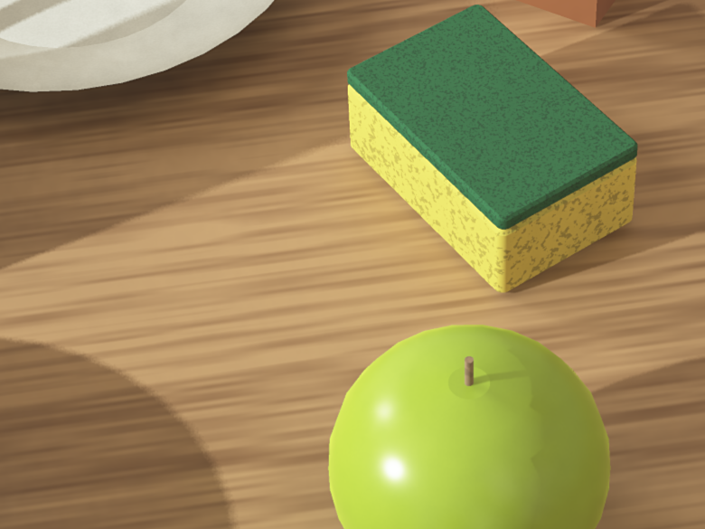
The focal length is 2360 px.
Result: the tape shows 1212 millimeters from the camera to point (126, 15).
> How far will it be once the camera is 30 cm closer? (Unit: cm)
91.2
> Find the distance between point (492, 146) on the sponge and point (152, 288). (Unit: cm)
17.1
